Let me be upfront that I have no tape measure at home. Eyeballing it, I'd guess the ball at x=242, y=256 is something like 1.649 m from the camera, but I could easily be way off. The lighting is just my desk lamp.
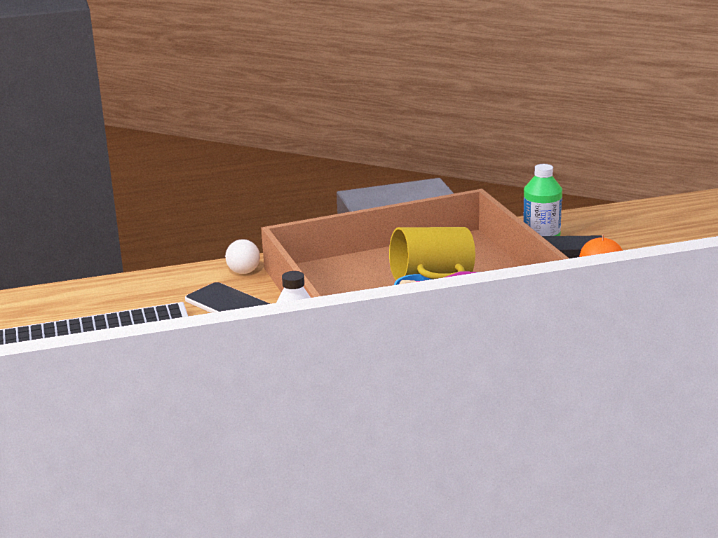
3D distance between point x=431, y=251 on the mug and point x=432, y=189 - 2.2 m
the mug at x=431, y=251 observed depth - 1.879 m
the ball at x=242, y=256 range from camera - 2.052 m
